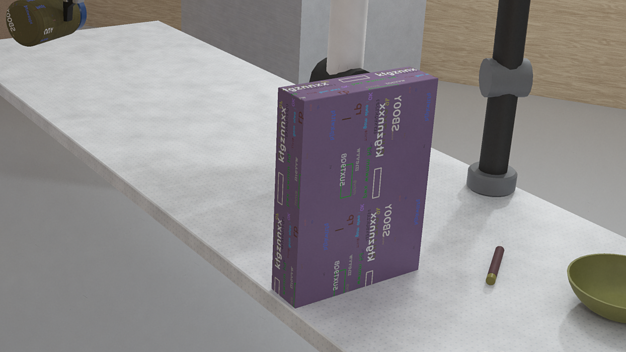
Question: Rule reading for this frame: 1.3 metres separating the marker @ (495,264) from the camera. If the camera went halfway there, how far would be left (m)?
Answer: 0.65 metres

